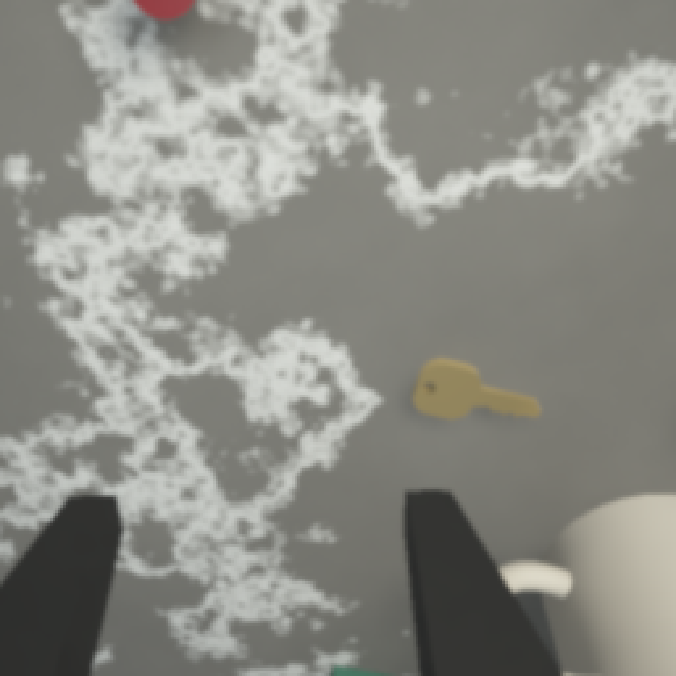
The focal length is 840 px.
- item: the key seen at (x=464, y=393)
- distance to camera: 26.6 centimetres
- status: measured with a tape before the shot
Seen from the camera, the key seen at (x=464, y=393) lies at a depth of 26.6 centimetres.
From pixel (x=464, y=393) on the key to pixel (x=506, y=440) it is 2.8 centimetres.
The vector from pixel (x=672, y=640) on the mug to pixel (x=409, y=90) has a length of 17.6 centimetres.
